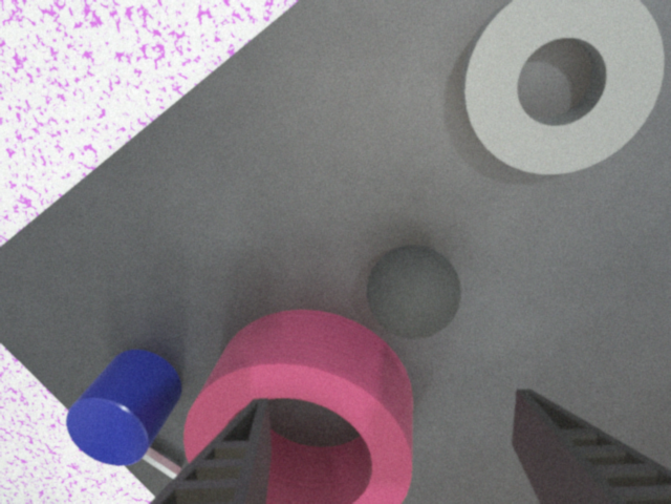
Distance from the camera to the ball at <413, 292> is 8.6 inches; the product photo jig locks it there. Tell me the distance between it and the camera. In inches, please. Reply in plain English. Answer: 8.6 inches, as you mentioned.
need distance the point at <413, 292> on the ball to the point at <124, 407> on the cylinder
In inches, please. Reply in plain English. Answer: I get 6.3 inches.
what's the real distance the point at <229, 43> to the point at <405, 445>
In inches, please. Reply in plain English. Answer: It comes to 7.8 inches.
